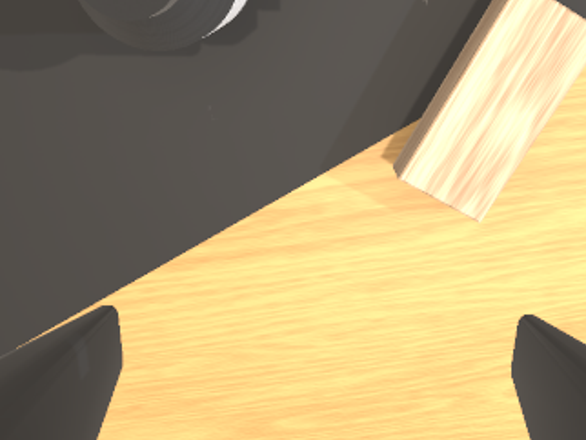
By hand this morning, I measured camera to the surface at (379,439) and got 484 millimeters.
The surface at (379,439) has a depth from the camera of 484 millimeters.
